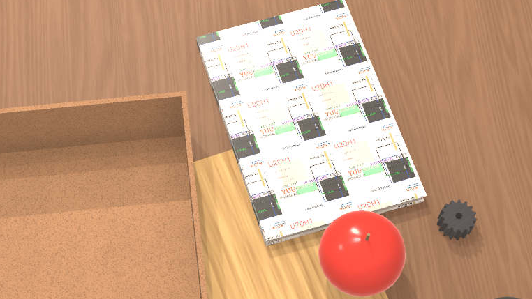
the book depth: 89.5 cm
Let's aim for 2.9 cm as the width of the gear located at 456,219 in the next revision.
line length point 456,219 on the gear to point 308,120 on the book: 15.1 cm
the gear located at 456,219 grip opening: 2.8 cm
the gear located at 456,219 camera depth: 85 cm
